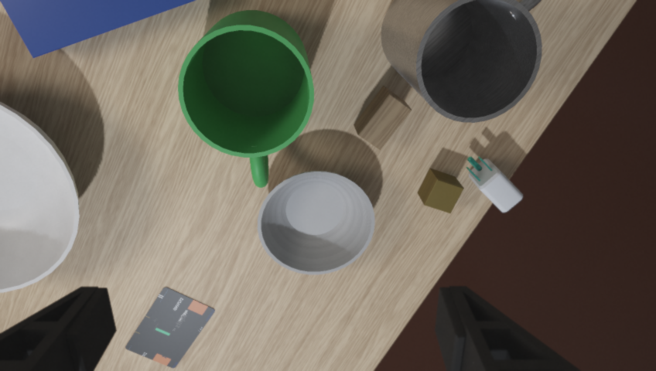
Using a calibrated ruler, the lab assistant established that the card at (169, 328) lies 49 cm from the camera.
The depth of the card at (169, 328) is 49 cm.
